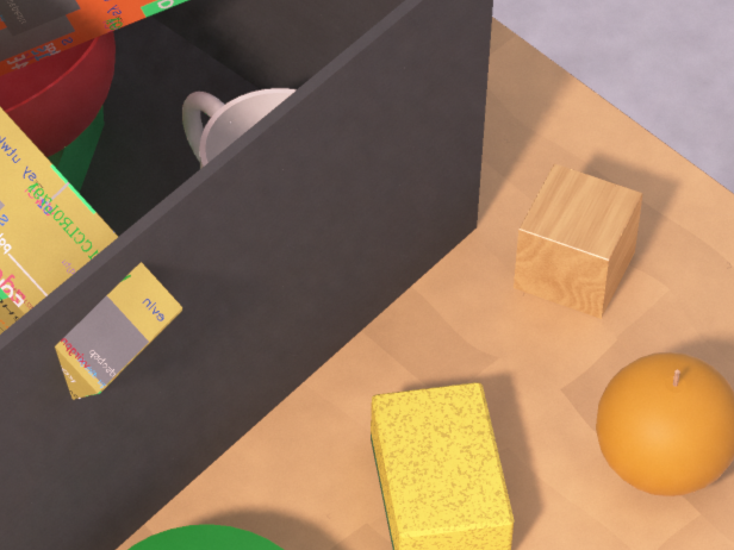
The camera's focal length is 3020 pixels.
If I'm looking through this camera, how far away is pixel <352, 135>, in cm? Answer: 146
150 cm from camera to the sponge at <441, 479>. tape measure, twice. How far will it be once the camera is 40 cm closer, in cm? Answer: 110
